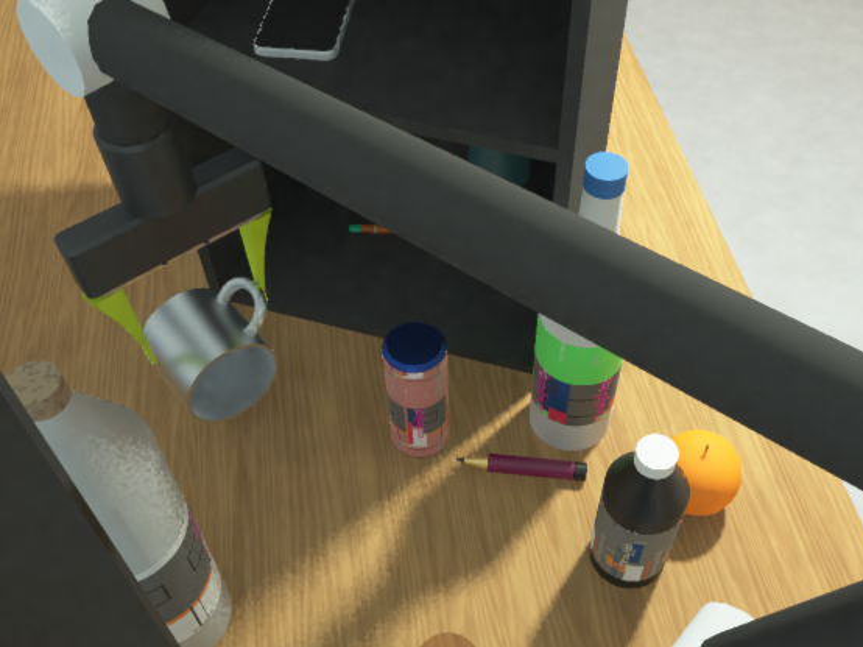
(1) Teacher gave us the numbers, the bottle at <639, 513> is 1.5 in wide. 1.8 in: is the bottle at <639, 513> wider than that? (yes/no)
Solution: no
